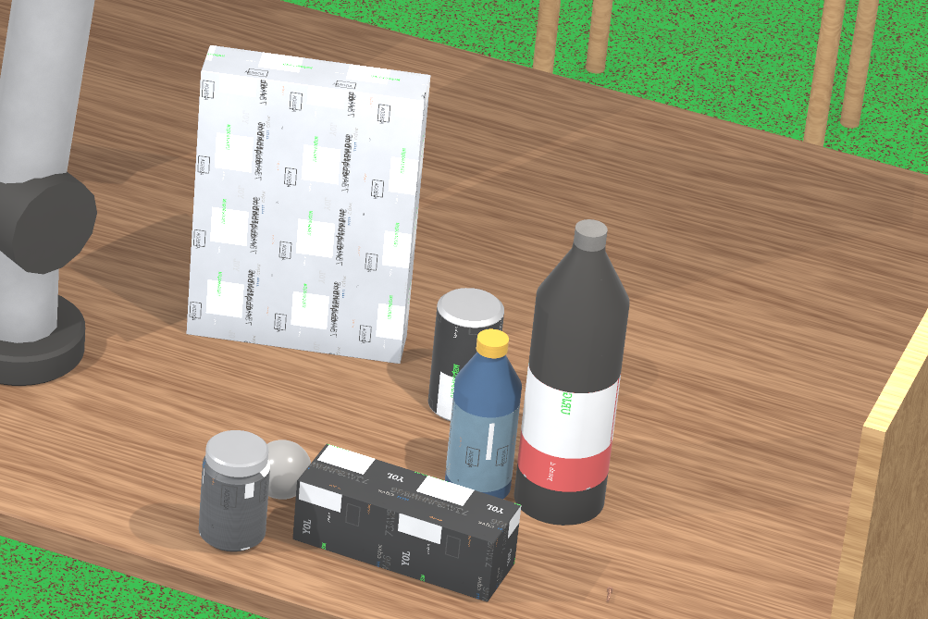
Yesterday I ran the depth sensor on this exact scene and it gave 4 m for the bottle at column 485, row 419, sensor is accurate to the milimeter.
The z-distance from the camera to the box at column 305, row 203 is 4.14 m.
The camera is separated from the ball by 4 m.
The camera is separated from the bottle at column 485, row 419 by 4 m.
